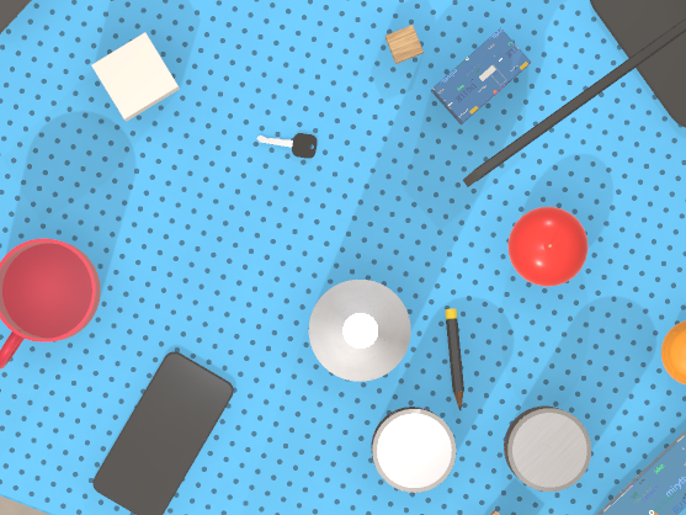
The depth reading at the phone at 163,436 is 489 cm.
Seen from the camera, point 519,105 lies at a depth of 490 cm.
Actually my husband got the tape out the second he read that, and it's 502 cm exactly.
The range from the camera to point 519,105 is 502 cm.
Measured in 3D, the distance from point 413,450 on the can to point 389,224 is 24 cm.
